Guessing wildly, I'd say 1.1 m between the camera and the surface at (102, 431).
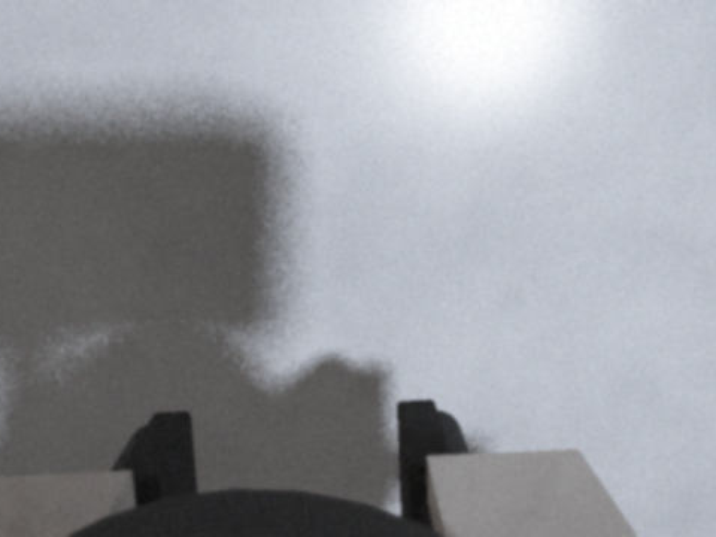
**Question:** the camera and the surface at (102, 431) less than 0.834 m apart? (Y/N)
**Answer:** Y

